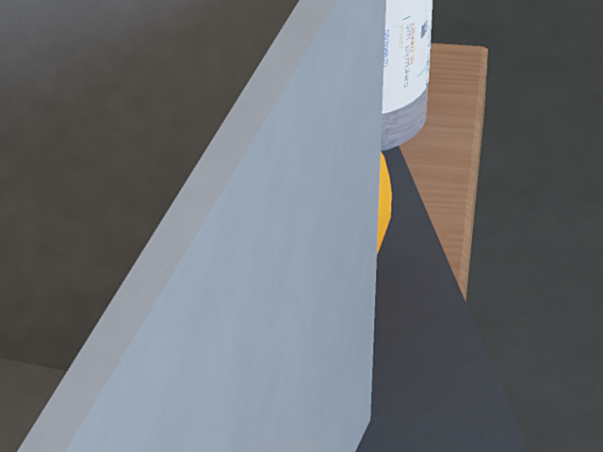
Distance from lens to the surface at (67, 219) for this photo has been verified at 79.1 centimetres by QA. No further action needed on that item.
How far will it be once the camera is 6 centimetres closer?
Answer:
Going by the figure you gave, it's 73.1 centimetres.
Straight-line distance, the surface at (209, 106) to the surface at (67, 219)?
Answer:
5.6 centimetres
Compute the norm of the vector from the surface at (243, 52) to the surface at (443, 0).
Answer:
It comes to 162.9 centimetres.
